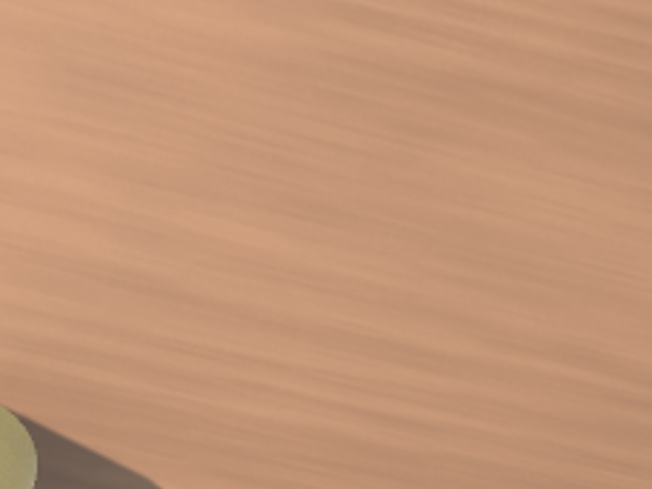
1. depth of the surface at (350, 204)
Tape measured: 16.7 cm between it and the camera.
16.7 cm.
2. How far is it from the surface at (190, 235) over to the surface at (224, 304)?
It comes to 1.3 cm.
